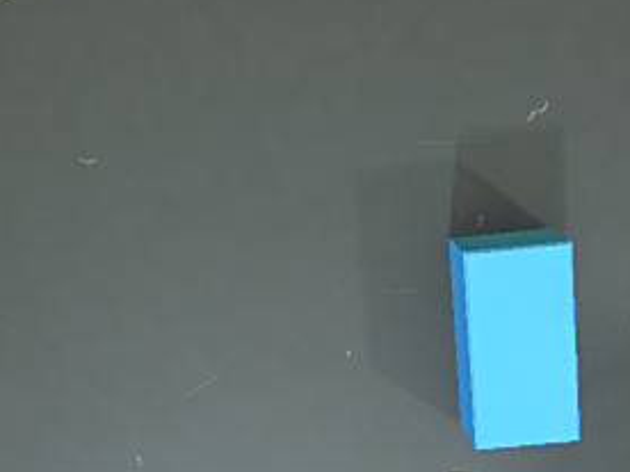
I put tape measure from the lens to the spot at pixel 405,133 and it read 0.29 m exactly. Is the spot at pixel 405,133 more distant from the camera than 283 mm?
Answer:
Yep
